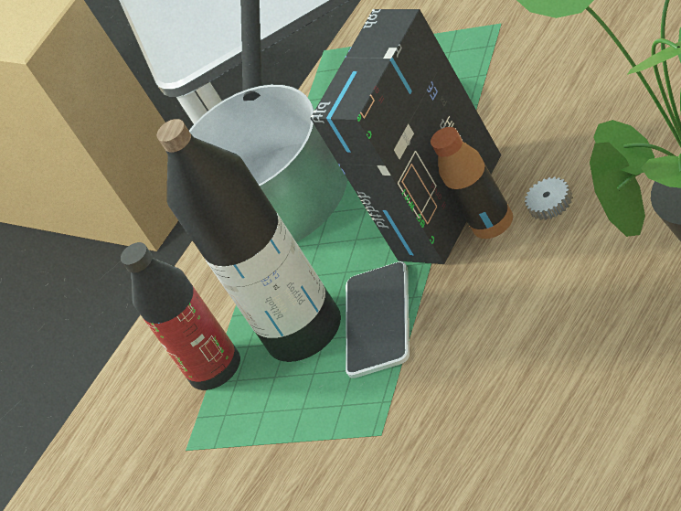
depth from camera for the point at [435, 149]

278cm.

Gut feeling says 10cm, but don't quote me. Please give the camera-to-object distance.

278cm.

